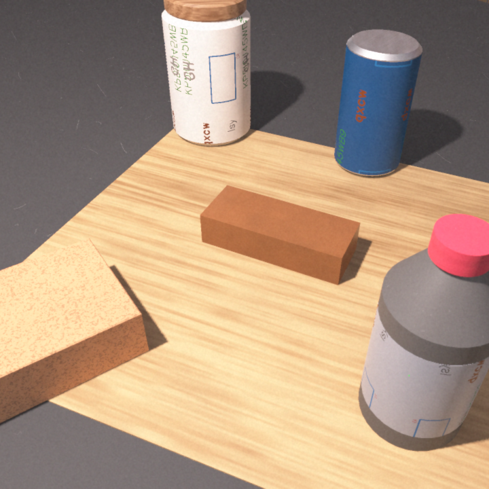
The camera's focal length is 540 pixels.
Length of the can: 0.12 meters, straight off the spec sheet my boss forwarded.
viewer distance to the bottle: 0.23 meters
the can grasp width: 0.06 meters
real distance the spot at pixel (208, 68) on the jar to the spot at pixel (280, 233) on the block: 0.17 meters
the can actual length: 0.12 meters
